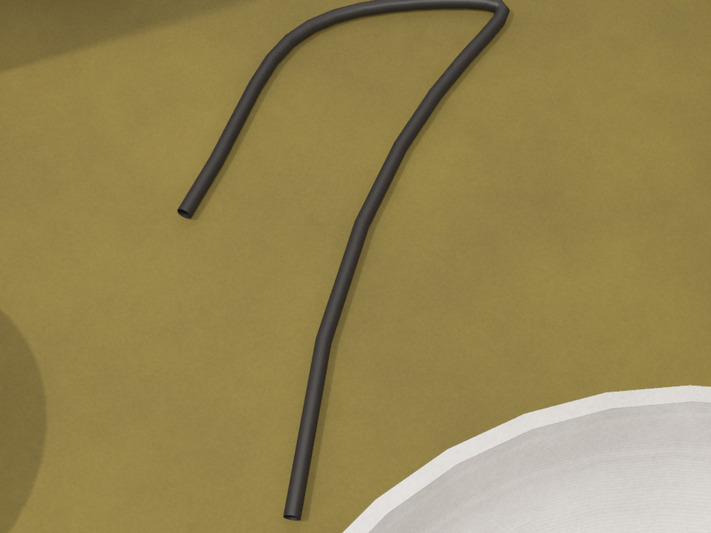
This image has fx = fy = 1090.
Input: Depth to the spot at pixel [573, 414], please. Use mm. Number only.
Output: 191
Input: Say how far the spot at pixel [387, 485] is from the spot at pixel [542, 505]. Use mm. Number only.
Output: 44
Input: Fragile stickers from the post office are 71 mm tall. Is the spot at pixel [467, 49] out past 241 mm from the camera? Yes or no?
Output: Yes
